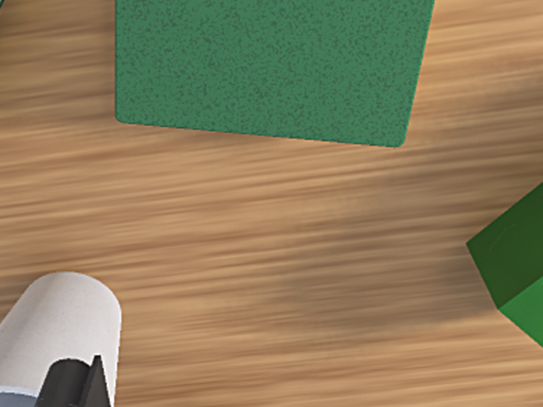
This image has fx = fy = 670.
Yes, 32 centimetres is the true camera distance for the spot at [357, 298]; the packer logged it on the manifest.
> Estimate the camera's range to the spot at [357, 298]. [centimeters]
32 centimetres
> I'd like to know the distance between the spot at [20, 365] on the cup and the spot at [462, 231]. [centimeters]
Roughly 19 centimetres
